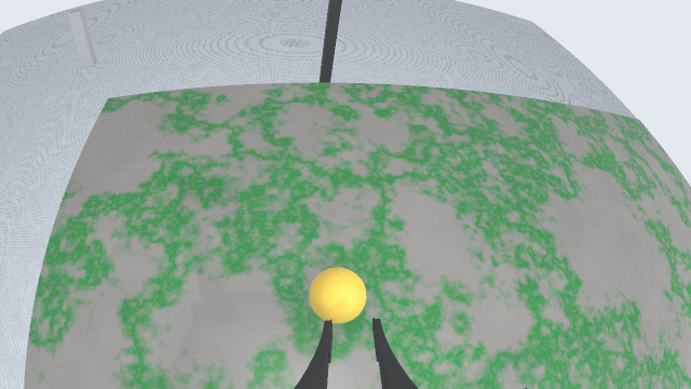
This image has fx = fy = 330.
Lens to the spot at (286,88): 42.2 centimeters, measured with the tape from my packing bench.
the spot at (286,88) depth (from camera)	42.2 centimeters
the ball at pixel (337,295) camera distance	21.2 centimeters
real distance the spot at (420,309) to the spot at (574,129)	48.9 centimeters
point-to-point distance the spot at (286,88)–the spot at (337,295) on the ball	30.7 centimeters
